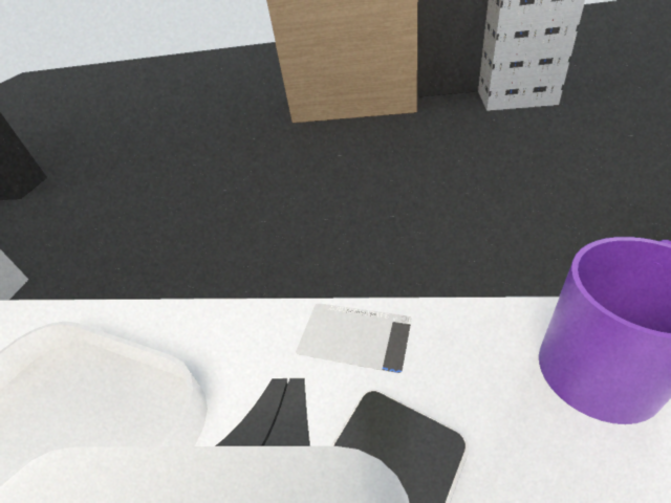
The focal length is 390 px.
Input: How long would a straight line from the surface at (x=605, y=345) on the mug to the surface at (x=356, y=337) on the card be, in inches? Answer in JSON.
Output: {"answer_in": 6.6}
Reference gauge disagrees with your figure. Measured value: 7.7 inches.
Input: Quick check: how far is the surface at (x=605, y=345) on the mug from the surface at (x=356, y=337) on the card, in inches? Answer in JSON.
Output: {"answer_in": 7.7}
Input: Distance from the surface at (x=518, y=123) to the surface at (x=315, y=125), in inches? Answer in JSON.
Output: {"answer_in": 54.2}
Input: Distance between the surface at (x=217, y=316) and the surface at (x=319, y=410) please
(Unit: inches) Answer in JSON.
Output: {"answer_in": 6.2}
